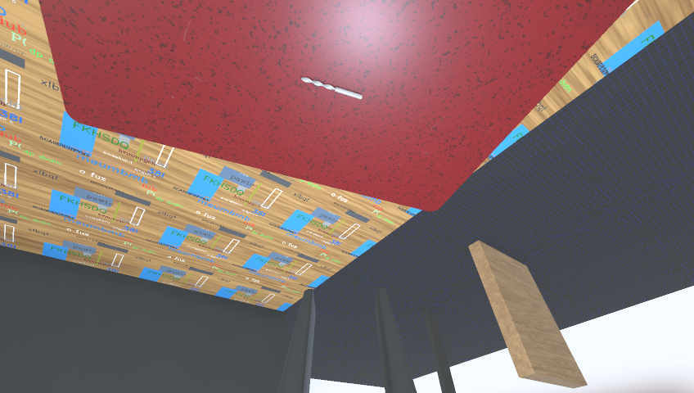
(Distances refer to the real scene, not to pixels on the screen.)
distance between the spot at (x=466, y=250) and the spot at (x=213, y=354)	213.3 cm
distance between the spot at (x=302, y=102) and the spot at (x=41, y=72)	27.8 cm
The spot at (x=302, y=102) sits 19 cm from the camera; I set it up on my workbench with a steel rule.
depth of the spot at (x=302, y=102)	19 cm
